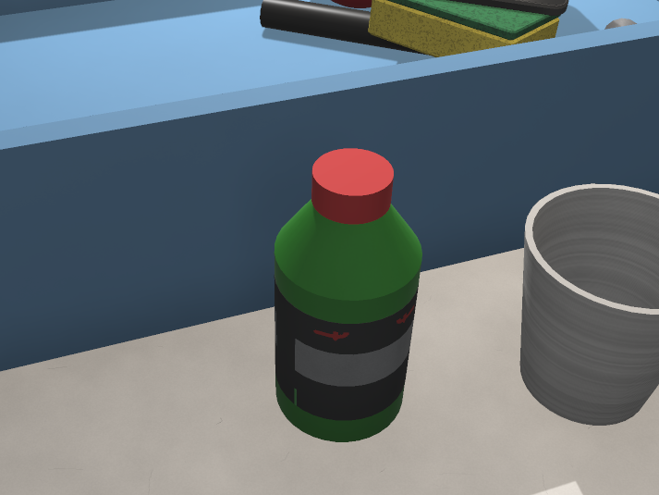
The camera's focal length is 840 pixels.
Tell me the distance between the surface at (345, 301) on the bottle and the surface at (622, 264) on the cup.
6 inches
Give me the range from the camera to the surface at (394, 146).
15.3 inches
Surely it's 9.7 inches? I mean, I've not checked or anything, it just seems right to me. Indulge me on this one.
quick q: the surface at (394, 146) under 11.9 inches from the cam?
no
